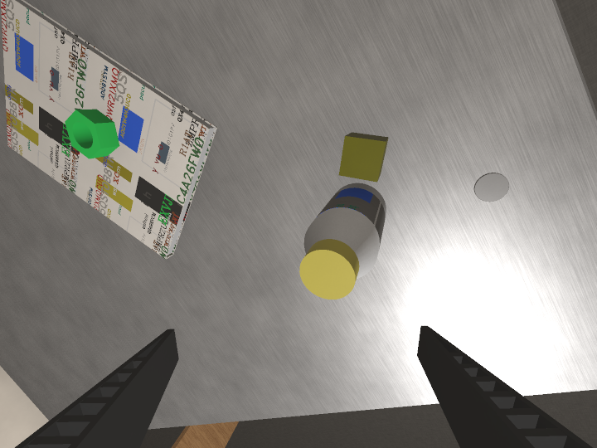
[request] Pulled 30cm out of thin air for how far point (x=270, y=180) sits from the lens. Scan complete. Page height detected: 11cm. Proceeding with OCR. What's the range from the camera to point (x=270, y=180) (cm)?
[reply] 25.7
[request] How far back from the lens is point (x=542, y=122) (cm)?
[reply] 17.9
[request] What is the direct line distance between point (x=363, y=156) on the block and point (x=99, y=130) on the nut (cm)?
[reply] 24
